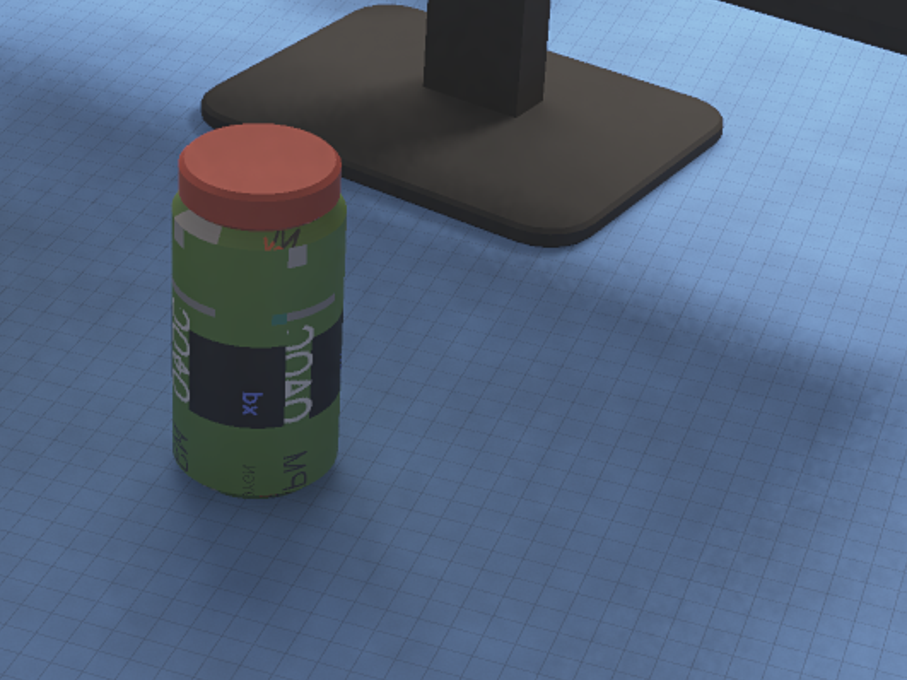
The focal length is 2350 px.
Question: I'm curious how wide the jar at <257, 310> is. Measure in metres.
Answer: I'd estimate 0.061m.

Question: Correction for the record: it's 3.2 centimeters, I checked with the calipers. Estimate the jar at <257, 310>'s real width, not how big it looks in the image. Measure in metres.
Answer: It's 0.032m, as stated.

